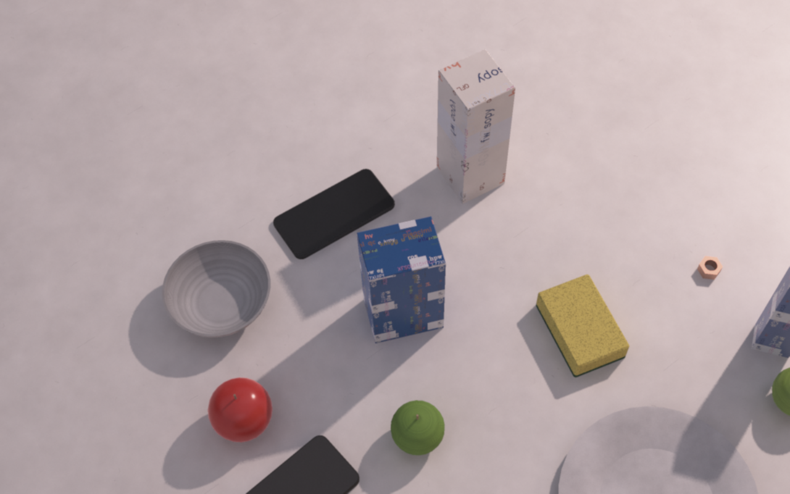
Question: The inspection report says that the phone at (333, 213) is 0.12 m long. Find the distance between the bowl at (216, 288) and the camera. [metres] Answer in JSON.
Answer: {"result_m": 1.1}

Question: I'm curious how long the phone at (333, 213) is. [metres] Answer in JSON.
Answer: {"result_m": 0.12}

